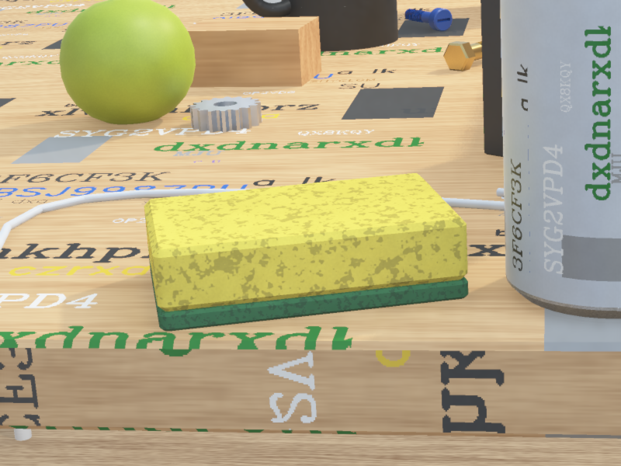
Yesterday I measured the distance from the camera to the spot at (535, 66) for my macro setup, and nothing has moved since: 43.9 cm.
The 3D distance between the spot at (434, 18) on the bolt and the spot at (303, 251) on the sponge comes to 58.9 cm.
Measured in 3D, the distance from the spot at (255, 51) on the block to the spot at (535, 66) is 43.9 cm.
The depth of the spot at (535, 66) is 43.9 cm.
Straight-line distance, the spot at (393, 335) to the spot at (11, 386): 13 cm.
